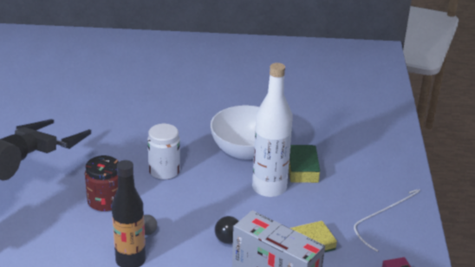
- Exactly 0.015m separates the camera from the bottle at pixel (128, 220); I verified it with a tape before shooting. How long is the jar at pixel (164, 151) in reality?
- around 0.12m
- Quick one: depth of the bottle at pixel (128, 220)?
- That 0.015m doesn't fit this picture. I'd estimate 1.57m.
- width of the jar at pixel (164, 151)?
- around 0.07m
